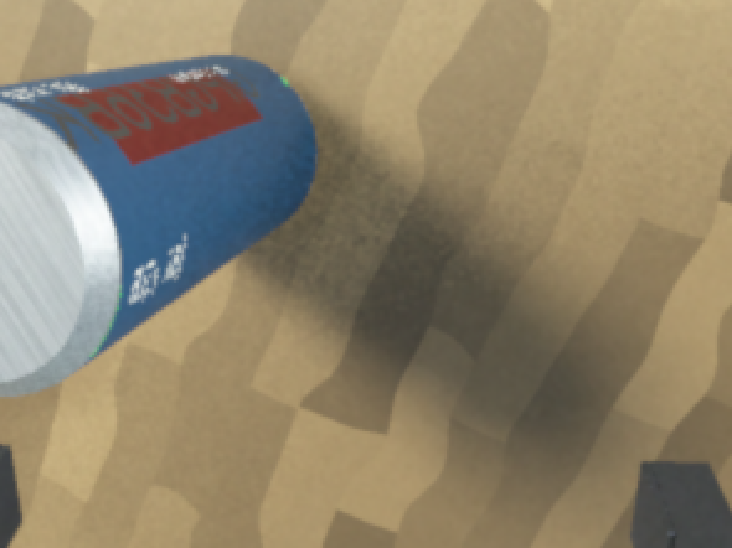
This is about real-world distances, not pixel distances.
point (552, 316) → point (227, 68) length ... 0.114 m
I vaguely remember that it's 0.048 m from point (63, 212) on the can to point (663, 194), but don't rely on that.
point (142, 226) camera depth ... 0.178 m
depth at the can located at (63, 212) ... 0.165 m
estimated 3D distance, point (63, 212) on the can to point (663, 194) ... 0.17 m
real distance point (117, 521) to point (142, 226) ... 0.191 m
